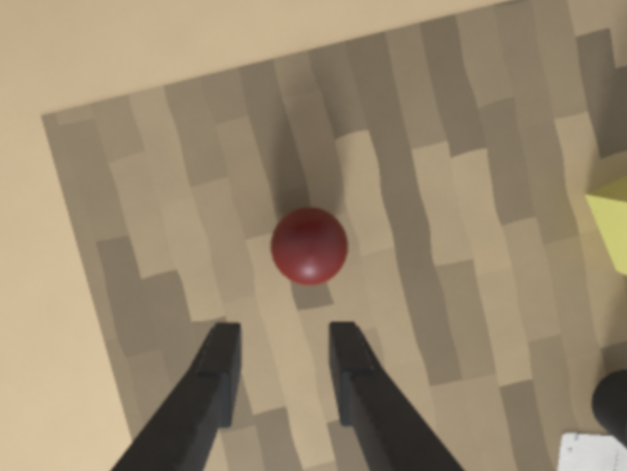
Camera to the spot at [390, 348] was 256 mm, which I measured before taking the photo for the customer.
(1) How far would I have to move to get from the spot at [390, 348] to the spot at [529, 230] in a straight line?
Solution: ~84 mm.
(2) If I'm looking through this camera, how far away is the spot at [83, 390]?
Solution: ~251 mm.
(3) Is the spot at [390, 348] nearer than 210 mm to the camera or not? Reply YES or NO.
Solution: NO.
